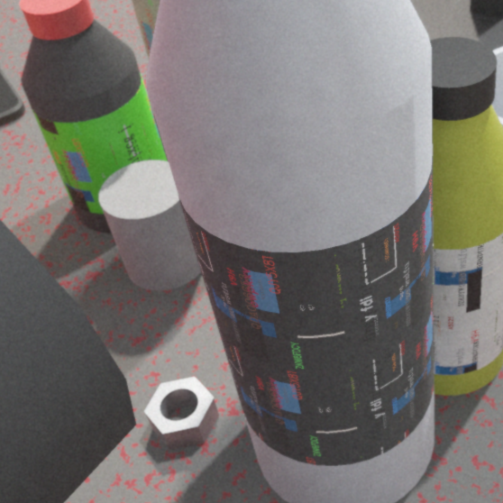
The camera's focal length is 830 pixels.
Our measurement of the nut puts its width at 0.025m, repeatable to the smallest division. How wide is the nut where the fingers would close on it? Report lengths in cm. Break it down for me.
Physical size = 2.5 cm (given)
Answer: 2.5 cm
